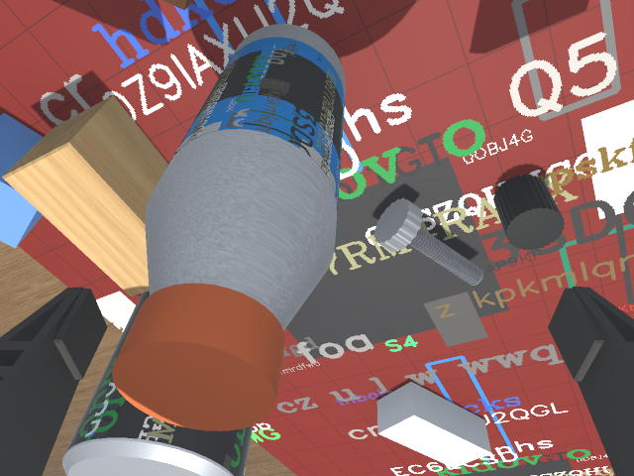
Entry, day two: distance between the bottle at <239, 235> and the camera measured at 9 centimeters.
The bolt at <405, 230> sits 20 centimeters from the camera.
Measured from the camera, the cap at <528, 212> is 18 centimeters away.
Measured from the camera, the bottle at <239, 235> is 9 centimeters away.
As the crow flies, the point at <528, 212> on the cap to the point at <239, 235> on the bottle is 14 centimeters.
